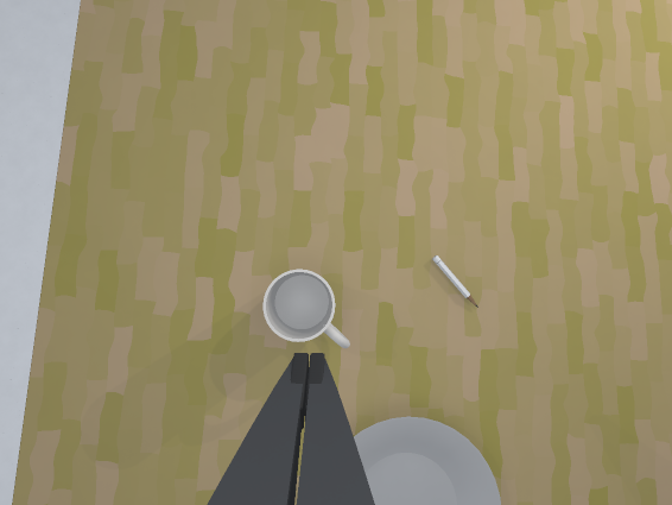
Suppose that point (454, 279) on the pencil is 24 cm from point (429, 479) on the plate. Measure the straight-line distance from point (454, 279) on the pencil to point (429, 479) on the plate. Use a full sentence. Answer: The 3D distance between point (454, 279) on the pencil and point (429, 479) on the plate comes to 24 cm.
